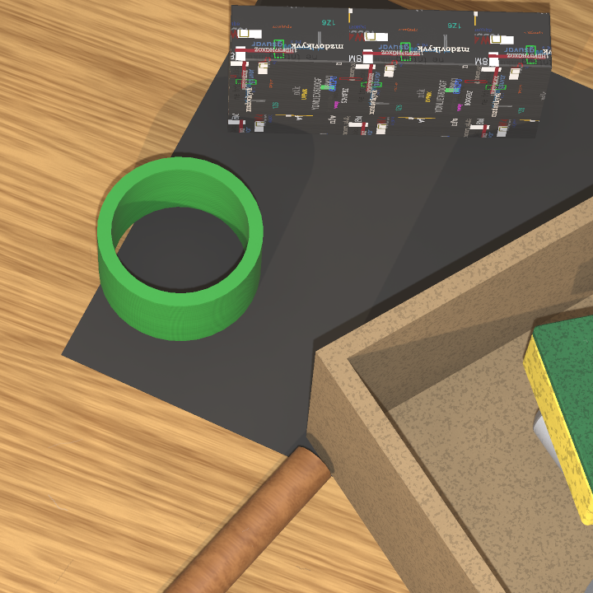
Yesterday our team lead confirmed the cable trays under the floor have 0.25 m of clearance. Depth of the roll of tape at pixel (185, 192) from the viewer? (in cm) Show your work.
Physical size ≈ 8.9 cm
Edge pixels: (98, 248), (261, 248)
Size in pixels = 261 - 98 = 163 px
Focal length ≈ 3130 px
Depth = focal length * physical size / size in pixels = 3130 * 8.9 / 163 = 170.9 cm
